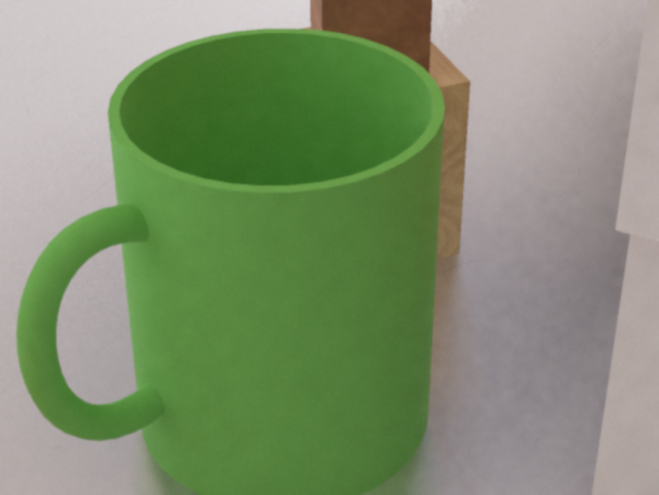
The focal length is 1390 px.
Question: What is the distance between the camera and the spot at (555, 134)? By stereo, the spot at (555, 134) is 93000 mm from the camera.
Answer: That 93000 mm doesn't fit this picture. I'd estimate 558 mm.

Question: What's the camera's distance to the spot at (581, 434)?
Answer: The camera is 414 mm from the spot at (581, 434).

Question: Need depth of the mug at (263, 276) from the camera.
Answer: About 342 mm.

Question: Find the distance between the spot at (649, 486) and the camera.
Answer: Roughly 364 mm from the viewpoint.

